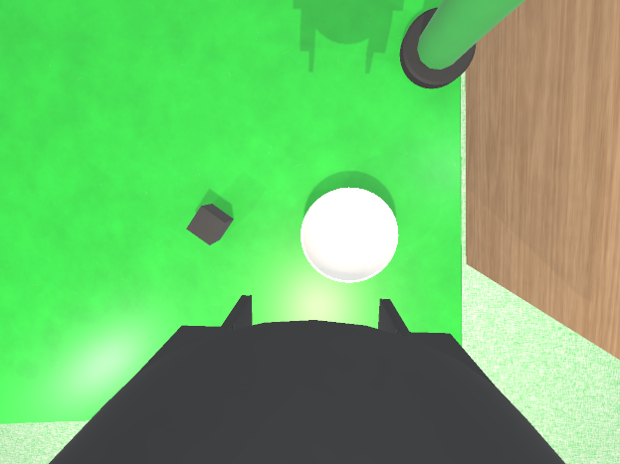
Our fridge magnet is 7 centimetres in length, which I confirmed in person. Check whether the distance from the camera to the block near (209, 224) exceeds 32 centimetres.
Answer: Yes.
